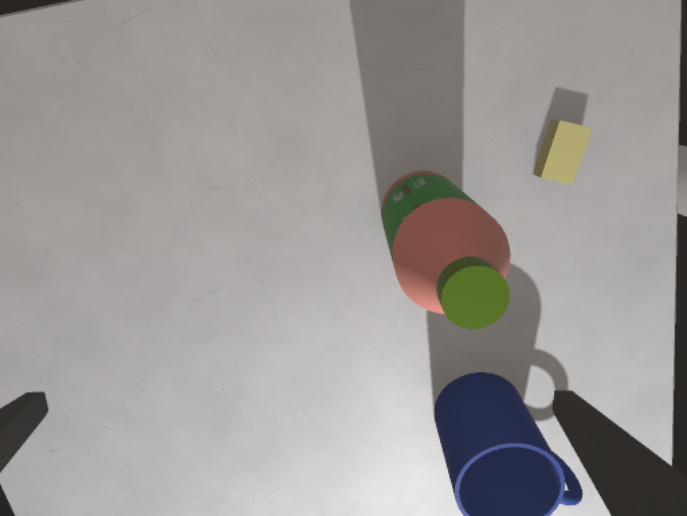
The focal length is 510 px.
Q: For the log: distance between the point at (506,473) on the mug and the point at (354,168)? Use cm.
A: 27.1 cm
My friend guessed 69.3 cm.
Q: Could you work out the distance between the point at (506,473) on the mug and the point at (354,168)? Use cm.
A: 27.1 cm
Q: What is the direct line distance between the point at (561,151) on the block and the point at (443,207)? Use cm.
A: 14.5 cm
